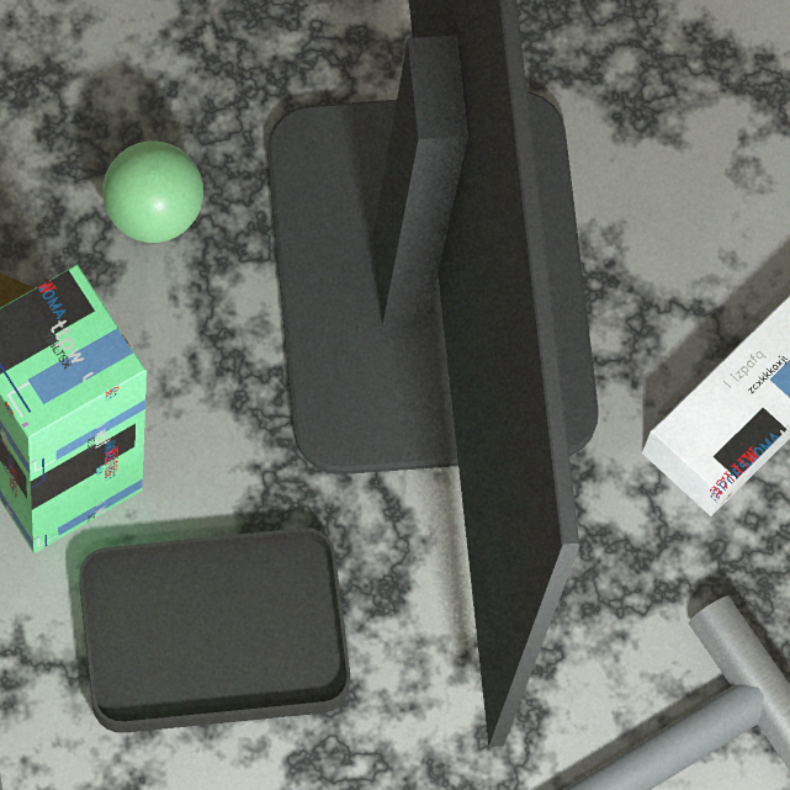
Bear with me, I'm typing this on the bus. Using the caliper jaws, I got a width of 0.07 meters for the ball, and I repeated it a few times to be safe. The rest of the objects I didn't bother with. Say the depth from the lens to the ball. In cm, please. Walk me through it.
Actual span = 7.0 cm (from the question)
Opposite edges: (102, 192), (202, 192)
Apparent span = 202 - 102 = 100 px
Focal length ≈ 4150 px
Depth = focal length · actual span / apparent span = 4150 · 7.0 / 100 = 290.5 cm
